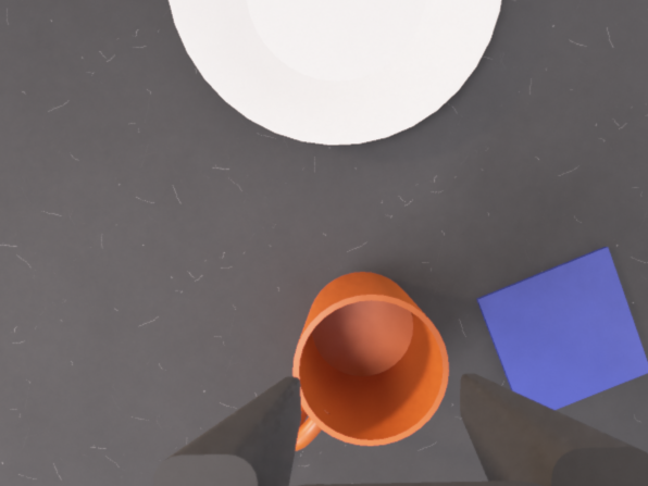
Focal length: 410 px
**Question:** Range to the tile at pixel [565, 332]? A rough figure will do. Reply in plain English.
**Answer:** Measured from the camera, the tile at pixel [565, 332] is 29 cm away.

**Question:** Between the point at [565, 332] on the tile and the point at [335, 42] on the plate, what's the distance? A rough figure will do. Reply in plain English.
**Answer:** The segment joining the point at [565, 332] on the tile and the point at [335, 42] on the plate has a length of 27 cm.

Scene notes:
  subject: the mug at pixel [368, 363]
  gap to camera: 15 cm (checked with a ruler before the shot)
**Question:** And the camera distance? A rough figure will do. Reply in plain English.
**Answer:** Along the camera's viewing axis, the mug at pixel [368, 363] is 15 cm out.

